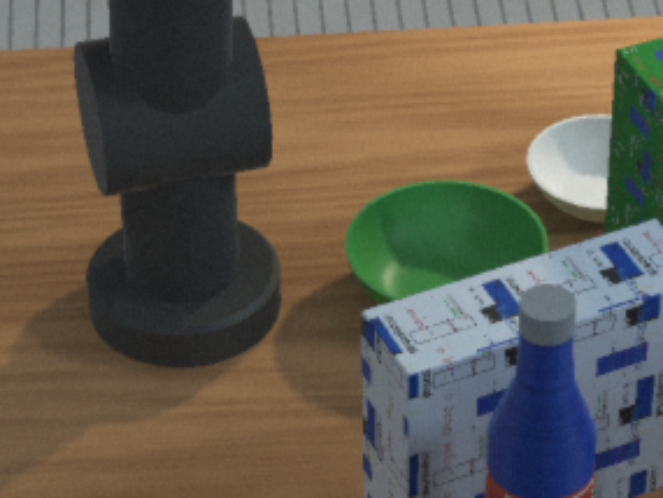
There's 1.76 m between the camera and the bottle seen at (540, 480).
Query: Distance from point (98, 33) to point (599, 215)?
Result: Roughly 2.22 m
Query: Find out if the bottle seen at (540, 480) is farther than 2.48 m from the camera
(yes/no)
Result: No
